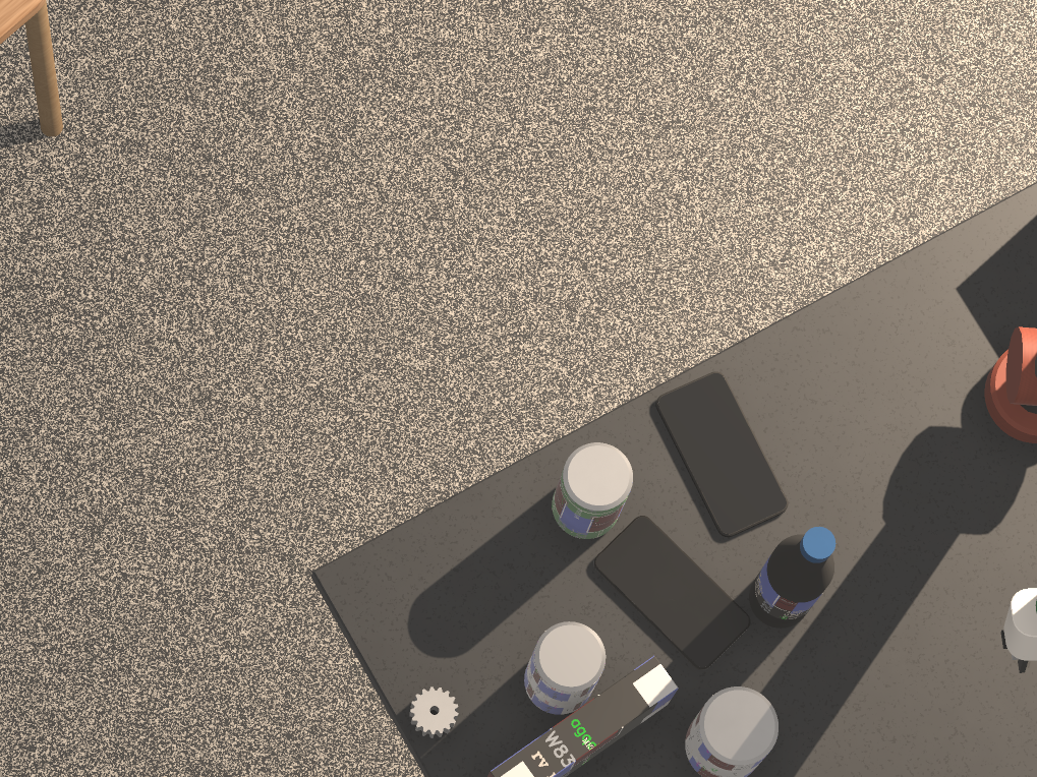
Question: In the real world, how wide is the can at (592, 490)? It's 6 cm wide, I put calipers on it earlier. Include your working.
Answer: True size: about 6.0 cm, as given
No estimate is needed, so the answer is 6.0 cm.
